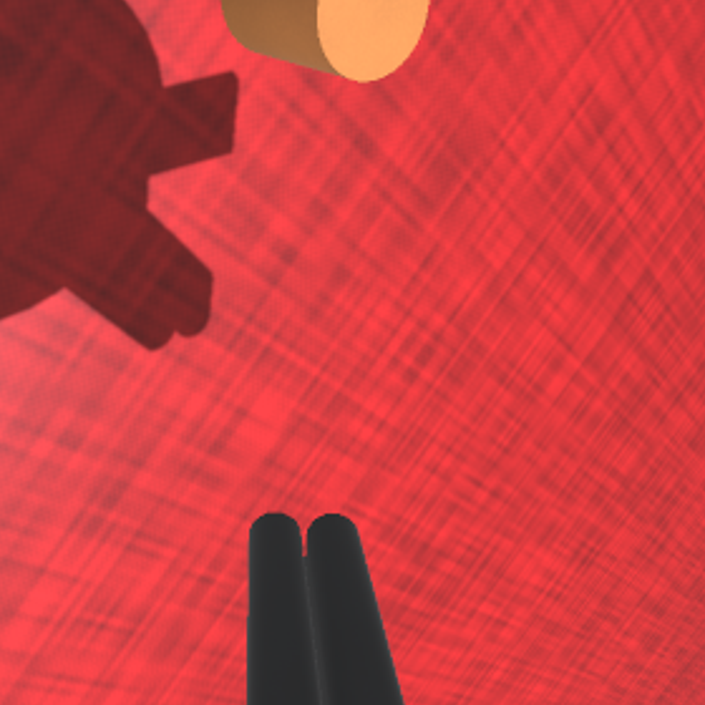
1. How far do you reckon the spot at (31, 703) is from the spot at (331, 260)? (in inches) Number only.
6
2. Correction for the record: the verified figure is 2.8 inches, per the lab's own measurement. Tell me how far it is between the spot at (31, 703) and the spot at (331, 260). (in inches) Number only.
2.8
